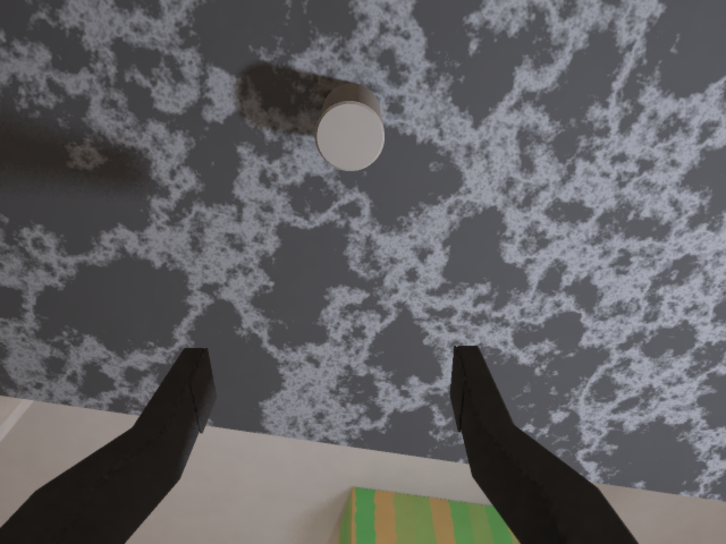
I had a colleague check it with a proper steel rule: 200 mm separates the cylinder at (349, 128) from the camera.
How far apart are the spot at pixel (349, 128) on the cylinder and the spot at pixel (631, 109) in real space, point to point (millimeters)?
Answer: 145 mm.
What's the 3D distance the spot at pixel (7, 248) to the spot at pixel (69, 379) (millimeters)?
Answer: 95 mm.
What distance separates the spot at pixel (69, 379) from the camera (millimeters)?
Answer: 325 mm.
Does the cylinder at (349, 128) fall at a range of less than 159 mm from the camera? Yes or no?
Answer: No.
